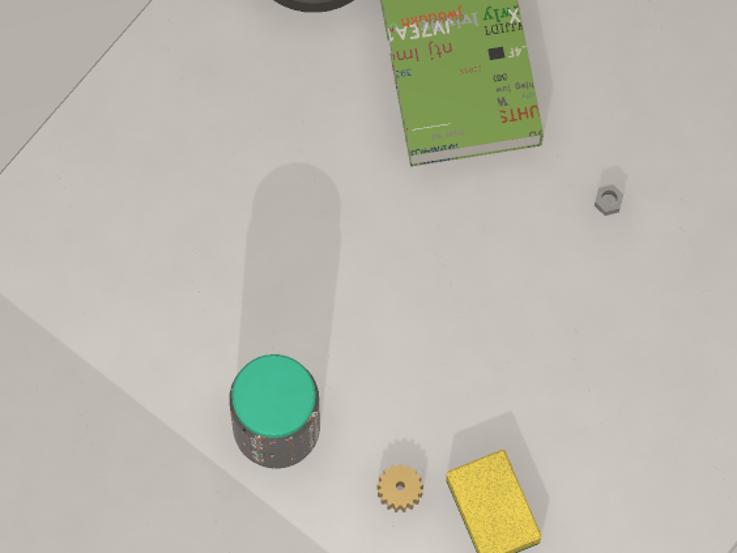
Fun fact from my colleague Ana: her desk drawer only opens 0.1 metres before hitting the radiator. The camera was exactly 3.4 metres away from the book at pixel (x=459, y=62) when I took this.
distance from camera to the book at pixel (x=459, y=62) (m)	3.4
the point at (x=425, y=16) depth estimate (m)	3.4
